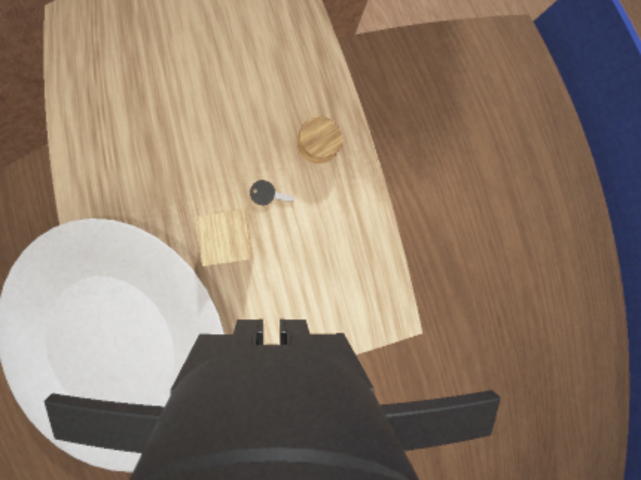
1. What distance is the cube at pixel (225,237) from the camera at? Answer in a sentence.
The cube at pixel (225,237) has a depth from the camera of 29.4 cm.
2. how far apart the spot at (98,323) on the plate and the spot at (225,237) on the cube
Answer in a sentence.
Going straight from the spot at (98,323) on the plate to the spot at (225,237) on the cube covers 16.1 cm.
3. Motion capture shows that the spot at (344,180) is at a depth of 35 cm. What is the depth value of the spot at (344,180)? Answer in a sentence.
The depth of the spot at (344,180) is 35 cm.
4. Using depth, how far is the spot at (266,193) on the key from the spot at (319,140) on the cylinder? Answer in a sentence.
The vector from the spot at (266,193) on the key to the spot at (319,140) on the cylinder has a length of 6.8 cm.
